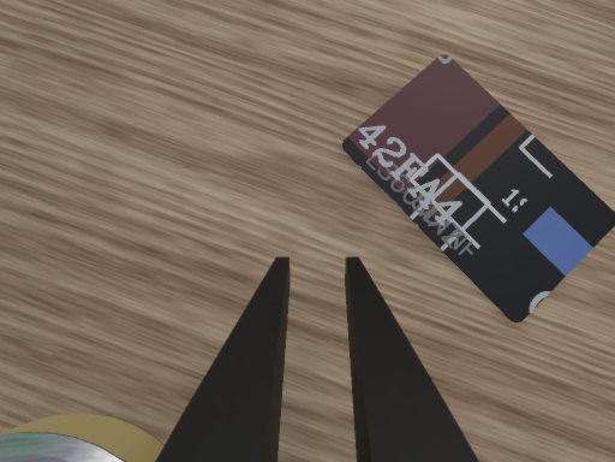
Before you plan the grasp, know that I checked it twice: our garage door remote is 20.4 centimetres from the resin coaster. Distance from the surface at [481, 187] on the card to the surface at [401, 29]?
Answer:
6.6 centimetres
